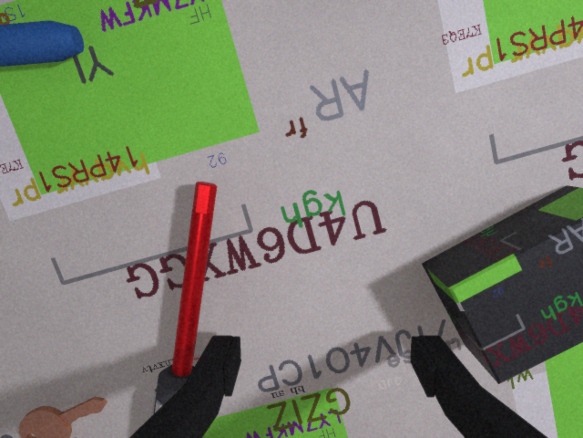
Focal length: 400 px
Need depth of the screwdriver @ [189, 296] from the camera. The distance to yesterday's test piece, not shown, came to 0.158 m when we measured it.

0.141 m

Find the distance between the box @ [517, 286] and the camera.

0.126 m

